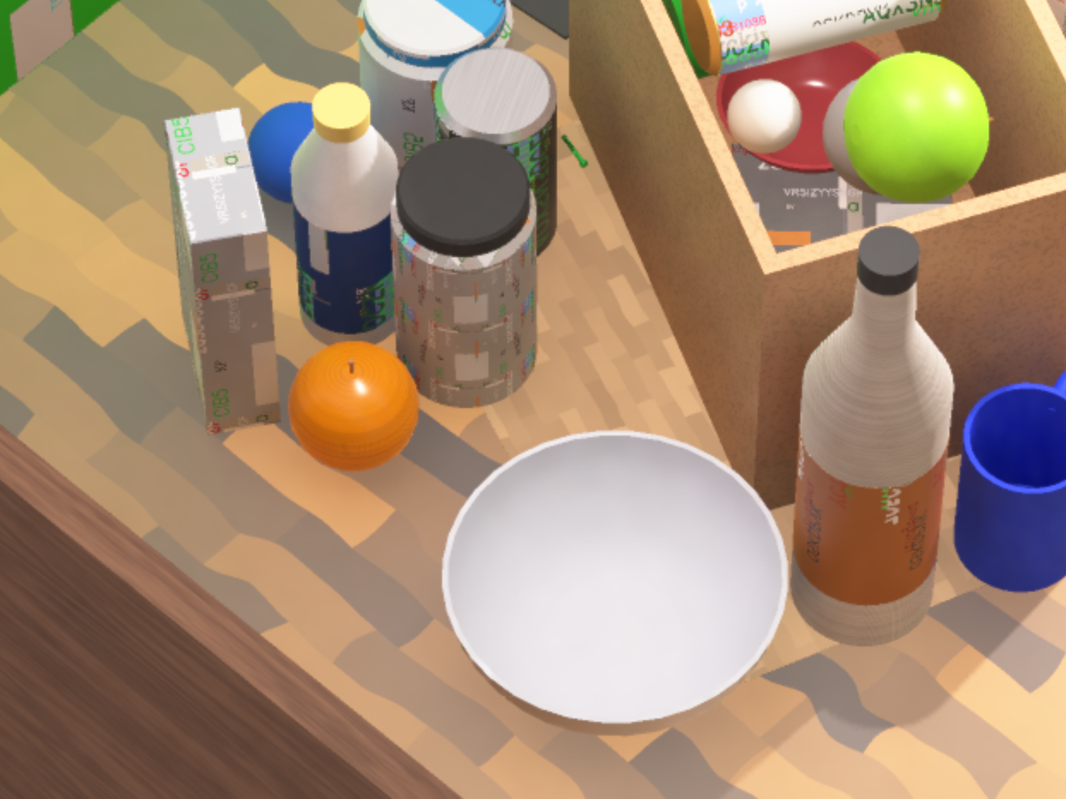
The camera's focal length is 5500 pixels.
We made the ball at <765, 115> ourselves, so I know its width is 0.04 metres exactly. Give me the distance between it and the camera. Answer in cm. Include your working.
True span = 4.0 cm (from the question)
Edge pixels: (738, 90), (789, 141)
Span in the image = √((789 - 738)² + (141 - 90)²) = 72 px
Depth = focal length × true span / span in the image = 5500 × 4.0 / 72 = 305.6 cm
